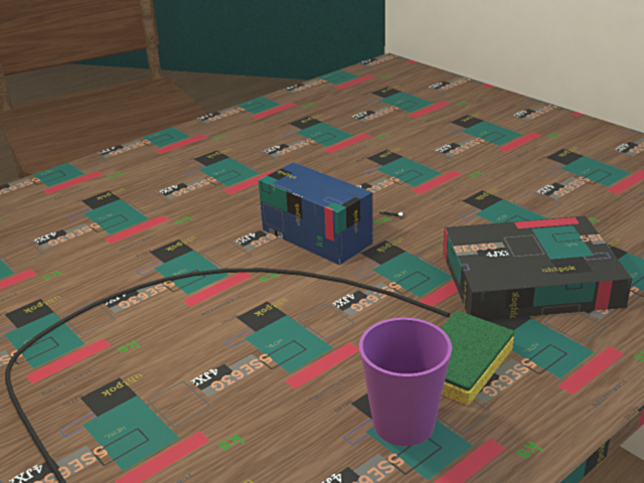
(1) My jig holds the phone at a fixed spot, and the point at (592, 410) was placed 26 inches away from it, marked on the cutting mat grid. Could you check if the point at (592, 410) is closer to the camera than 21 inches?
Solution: nope
